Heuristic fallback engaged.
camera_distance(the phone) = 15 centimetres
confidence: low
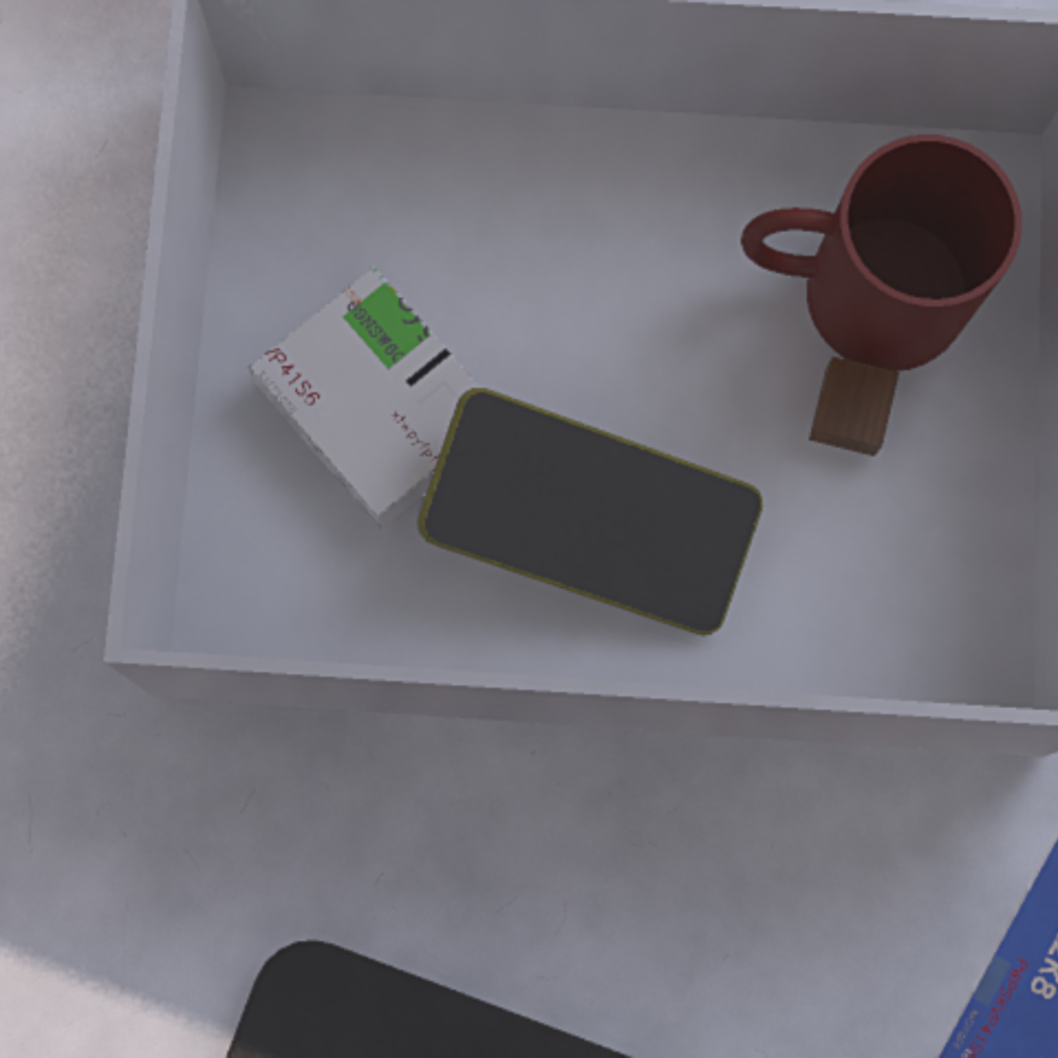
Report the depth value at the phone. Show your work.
Real span ≈ 7.1 cm
Opposite edges: (564, 587), (617, 435)
Apparent span = √((617 − 564)² + (587 − 435)²) = 161 px
Focal length ≈ 2060 px
Distance = focal length × real span / apparent span = 2060 × 7.1 / 161 = 90.8 cm
